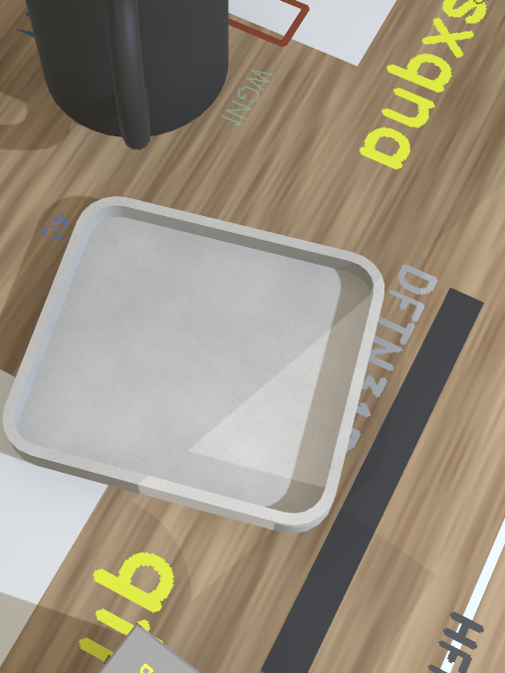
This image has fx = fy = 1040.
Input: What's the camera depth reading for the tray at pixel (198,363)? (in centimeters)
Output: about 37.3 cm
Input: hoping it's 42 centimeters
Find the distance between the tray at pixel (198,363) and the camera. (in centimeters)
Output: about 37.3 cm
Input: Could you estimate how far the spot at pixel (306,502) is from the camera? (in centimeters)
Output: about 35.3 cm
